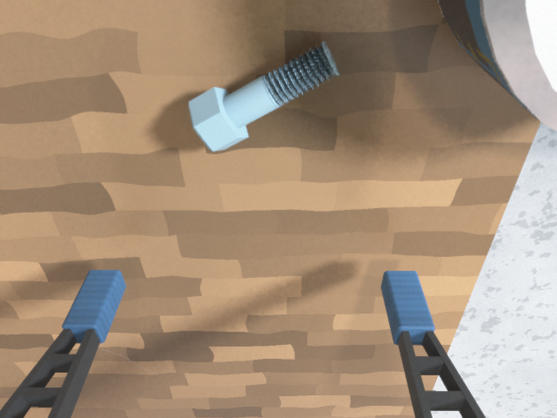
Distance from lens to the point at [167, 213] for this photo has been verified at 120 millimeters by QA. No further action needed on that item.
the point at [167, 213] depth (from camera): 120 millimeters
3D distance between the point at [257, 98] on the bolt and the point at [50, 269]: 94 millimeters
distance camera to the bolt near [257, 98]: 88 millimeters
